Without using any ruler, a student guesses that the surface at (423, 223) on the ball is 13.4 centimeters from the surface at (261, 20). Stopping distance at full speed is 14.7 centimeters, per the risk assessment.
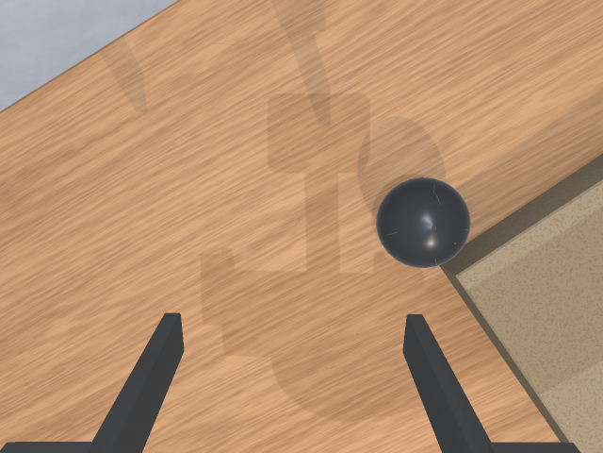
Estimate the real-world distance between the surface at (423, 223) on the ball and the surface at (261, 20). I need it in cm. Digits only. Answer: 12.2
